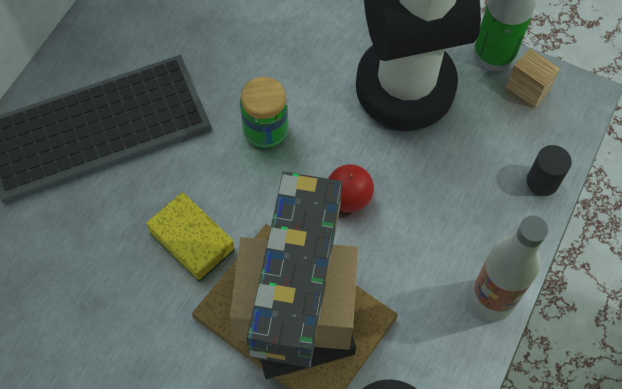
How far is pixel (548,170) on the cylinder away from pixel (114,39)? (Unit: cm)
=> Close to 65.6 cm.
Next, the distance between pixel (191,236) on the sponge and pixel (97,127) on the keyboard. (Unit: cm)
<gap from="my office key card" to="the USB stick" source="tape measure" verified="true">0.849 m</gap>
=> Around 22.4 cm, point to point.
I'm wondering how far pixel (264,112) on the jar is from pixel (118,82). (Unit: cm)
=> About 24.7 cm, straight-line.
